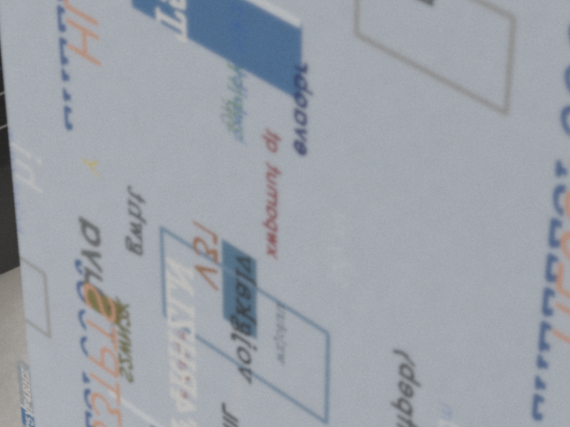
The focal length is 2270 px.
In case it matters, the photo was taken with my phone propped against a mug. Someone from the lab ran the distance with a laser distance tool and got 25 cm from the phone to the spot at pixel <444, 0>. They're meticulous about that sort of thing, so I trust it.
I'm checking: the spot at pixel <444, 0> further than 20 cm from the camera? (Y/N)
Y

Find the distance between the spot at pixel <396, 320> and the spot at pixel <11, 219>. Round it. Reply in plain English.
As the crow flies, the spot at pixel <396, 320> to the spot at pixel <11, 219> is 27 cm.

